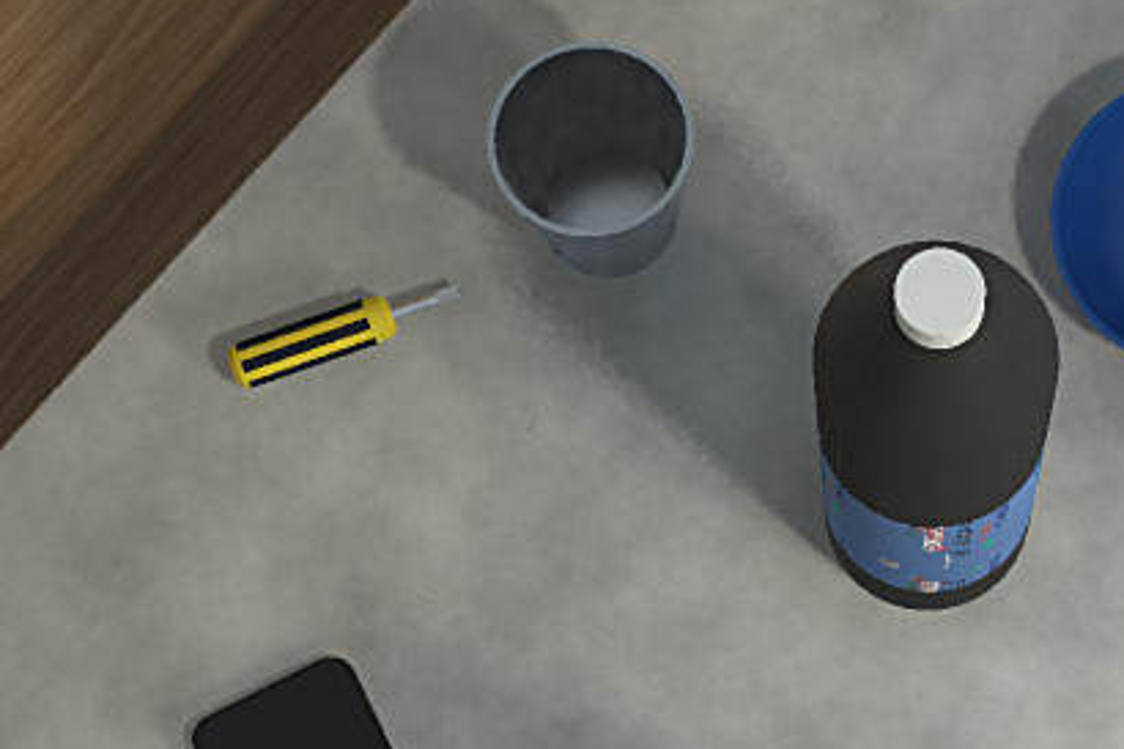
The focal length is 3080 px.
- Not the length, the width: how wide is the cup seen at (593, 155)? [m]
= 0.09
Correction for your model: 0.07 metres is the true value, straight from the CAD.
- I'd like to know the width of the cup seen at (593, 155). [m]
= 0.07
